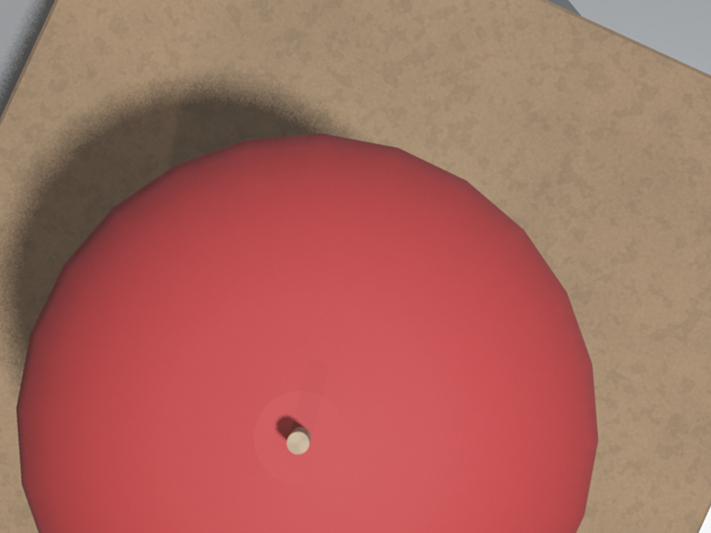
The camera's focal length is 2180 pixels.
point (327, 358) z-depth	10 inches.
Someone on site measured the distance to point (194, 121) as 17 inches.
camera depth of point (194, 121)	17 inches.
